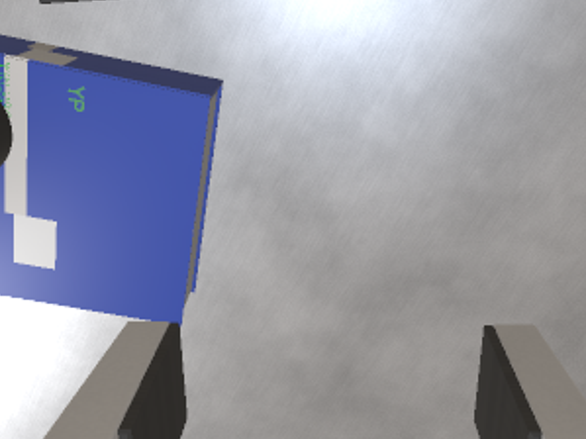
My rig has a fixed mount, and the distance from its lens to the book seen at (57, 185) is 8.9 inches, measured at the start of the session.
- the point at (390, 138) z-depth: 9.3 inches
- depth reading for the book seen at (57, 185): 8.9 inches
